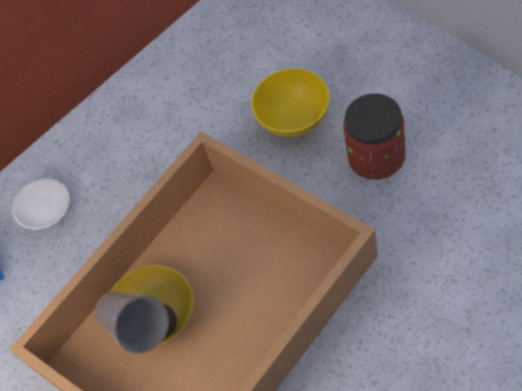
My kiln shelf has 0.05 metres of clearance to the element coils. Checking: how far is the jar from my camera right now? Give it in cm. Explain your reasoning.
True span ≈ 8.0 cm
Edge pixels: (345, 136), (404, 136)
Span in the image = 404 − 345 = 59 px
Focal length ≈ 850 px
Depth = focal length × true span / span in the image = 850 × 8.0 / 59 = 115.3 cm
